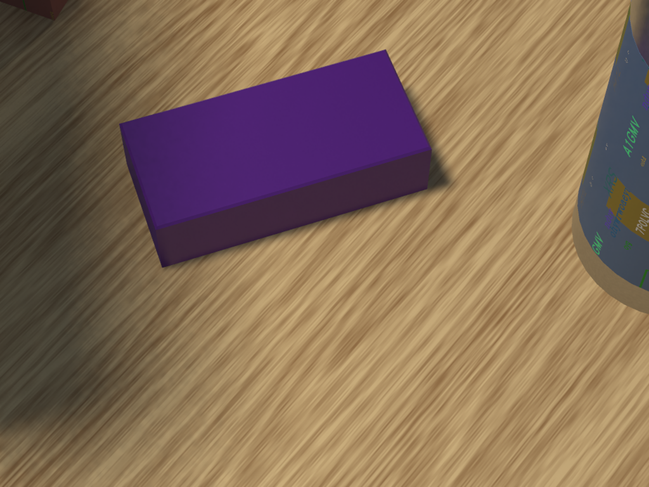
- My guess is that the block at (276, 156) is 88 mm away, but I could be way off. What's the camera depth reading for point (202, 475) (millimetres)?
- 505 mm
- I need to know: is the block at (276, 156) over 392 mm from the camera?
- yep
